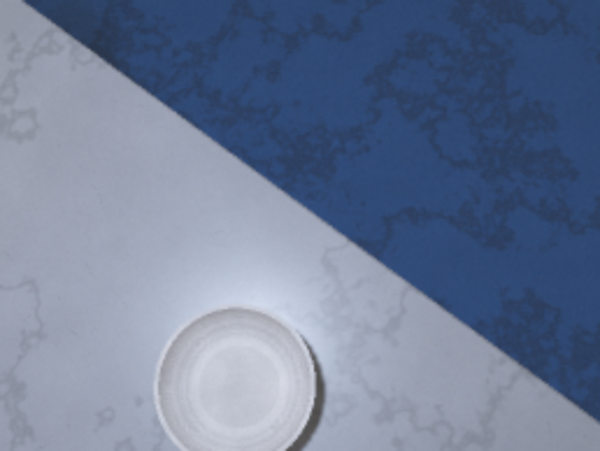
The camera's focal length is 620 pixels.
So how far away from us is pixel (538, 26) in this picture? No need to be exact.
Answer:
57in
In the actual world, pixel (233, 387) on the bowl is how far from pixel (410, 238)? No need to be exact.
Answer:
38in
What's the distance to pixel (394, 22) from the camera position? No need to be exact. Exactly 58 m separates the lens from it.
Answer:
I think there's been a mix-up: it looks like 58in, not 58 m.
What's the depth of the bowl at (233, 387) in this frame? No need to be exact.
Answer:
15in
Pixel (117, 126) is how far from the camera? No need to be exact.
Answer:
18in
